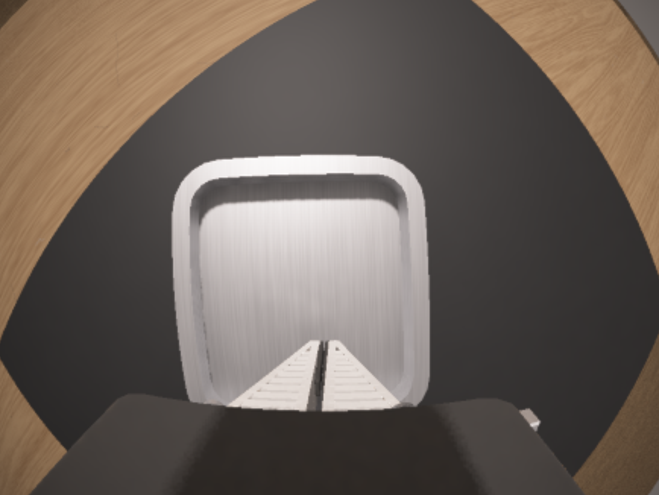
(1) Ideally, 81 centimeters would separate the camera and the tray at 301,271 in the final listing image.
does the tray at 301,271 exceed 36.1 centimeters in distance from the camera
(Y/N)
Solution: N
